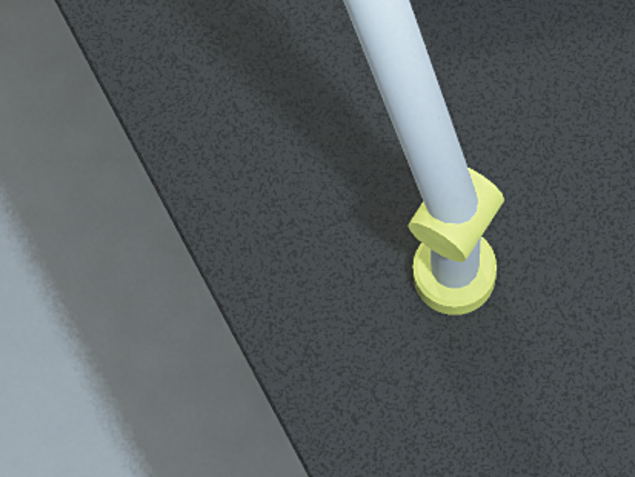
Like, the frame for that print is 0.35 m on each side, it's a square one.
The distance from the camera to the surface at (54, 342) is 3.13 m.
